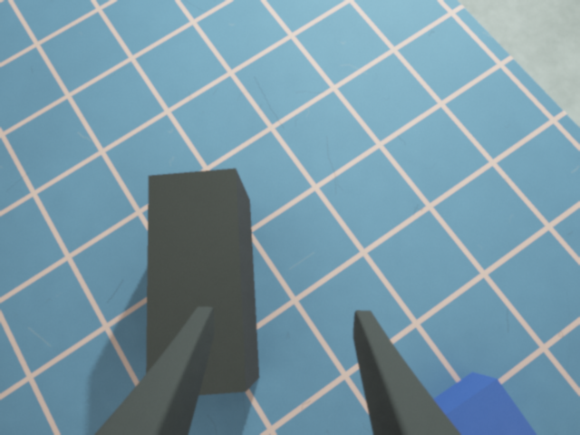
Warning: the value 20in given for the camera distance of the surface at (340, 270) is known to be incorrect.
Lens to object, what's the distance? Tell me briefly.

About 9.5in from the camera.

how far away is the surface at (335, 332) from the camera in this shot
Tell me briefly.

Estimated at 9.2in.

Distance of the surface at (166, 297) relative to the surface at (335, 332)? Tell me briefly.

Approximately 3.8in.

